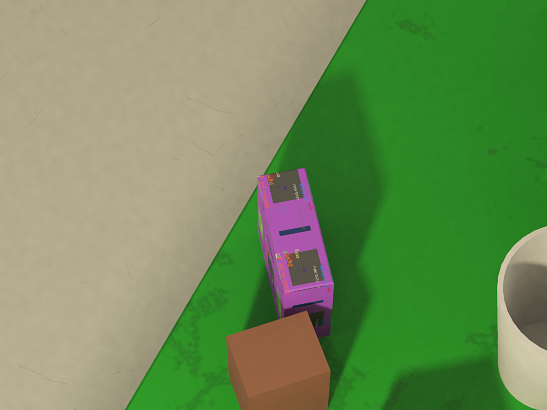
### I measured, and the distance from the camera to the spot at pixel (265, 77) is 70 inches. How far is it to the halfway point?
35 inches

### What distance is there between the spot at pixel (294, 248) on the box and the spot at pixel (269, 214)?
1 inch

